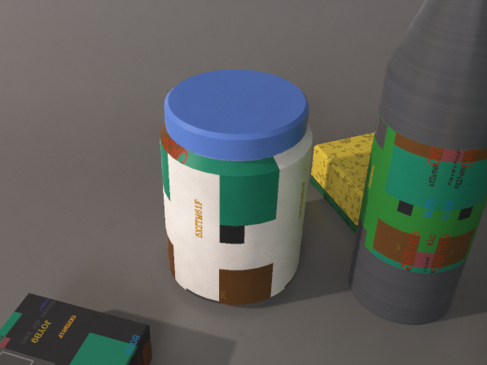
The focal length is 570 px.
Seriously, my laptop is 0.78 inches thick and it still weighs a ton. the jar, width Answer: 3 inches
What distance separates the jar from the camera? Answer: 10.8 inches
